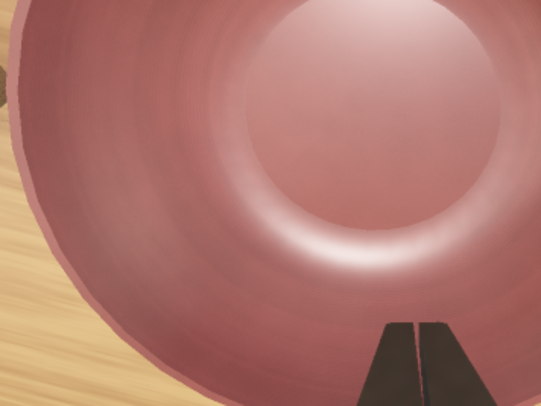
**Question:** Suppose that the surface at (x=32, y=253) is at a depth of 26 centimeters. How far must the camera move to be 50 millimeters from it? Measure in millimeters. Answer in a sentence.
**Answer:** It works out to 210 millimeters.

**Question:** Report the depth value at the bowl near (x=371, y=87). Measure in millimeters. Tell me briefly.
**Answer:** Depth: 205 millimeters.

